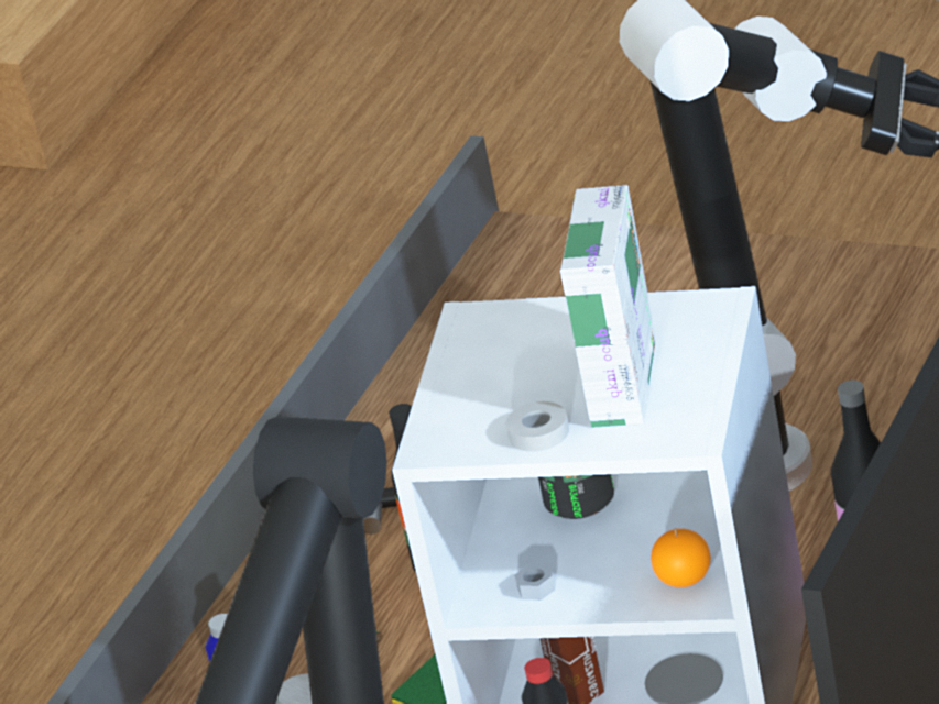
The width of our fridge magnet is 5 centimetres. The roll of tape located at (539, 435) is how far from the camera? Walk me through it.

Real span ≈ 6.6 cm
Edge pixels: (507, 433), (567, 419)
Span in the image = √((567 − 507)² + (433 − 419)²) = 62 px
Focal length ≈ 3920 px
Distance from the camera = focal length × real span / span in the image = 3920 × 6.6 / 62 = 417.3 cm
